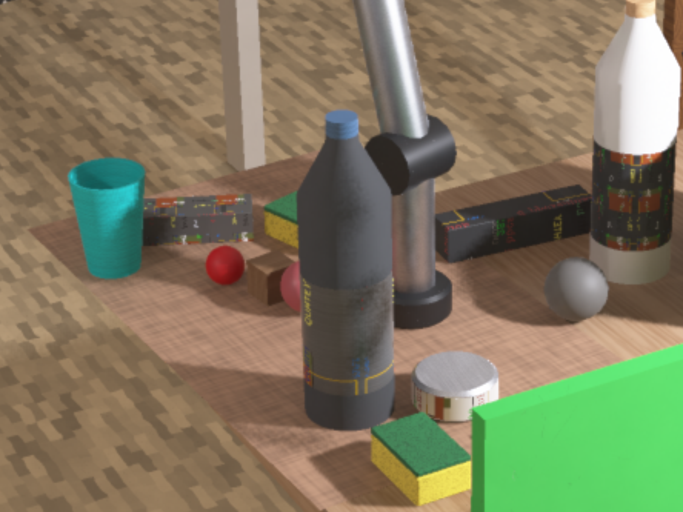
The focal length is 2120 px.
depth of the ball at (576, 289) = 2.17 m
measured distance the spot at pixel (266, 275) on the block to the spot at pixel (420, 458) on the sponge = 0.39 m
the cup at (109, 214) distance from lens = 2.28 m
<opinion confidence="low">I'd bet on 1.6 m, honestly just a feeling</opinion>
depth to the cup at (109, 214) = 2.28 m
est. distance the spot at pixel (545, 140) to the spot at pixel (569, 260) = 2.34 m
